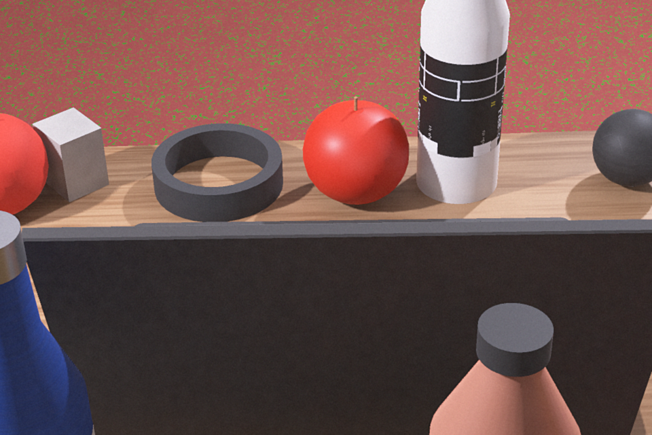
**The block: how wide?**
0.041 meters.

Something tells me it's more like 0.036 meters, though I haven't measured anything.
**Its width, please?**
0.041 meters.

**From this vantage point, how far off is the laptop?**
0.627 meters.

